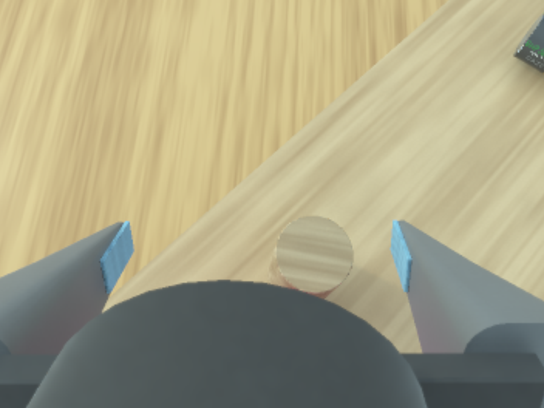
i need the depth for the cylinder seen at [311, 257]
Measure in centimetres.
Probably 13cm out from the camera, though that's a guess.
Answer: 17.2
